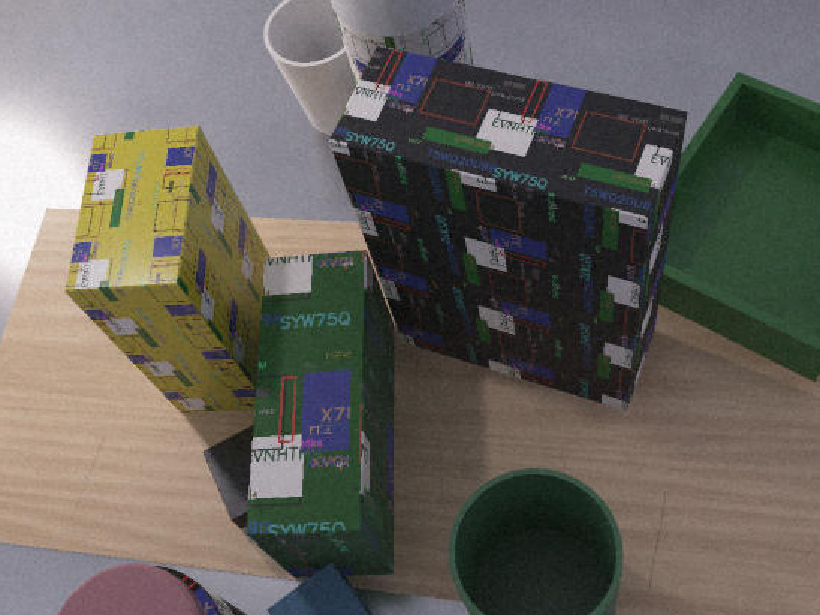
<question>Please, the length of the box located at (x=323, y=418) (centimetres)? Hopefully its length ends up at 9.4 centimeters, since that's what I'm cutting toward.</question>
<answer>The longest visible dimension of the box located at (x=323, y=418) is 17.6 centimeters.</answer>
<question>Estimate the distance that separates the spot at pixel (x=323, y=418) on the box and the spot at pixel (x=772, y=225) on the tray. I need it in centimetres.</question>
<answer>Going straight from the spot at pixel (x=323, y=418) on the box to the spot at pixel (x=772, y=225) on the tray covers 31.8 centimeters.</answer>
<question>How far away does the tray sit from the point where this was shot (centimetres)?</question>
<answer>The z-distance from the camera to the tray is 63.4 centimeters.</answer>
